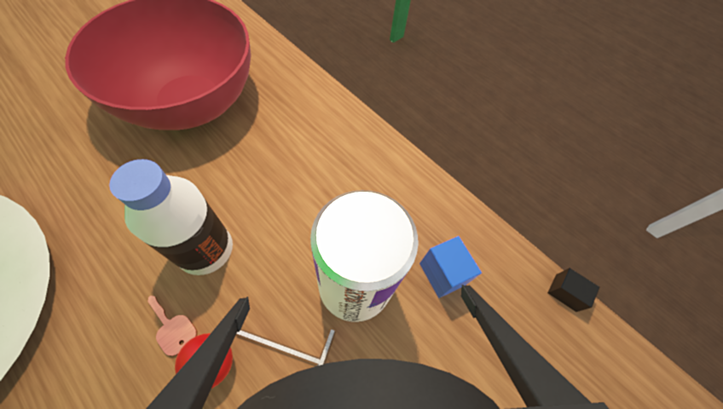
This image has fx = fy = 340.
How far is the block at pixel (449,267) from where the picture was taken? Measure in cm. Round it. 28 cm
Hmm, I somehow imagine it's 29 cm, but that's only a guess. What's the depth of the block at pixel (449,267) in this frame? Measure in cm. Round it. 28 cm
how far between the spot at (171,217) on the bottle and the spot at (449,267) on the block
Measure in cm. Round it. 21 cm
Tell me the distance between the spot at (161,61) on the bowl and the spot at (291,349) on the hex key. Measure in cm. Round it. 37 cm
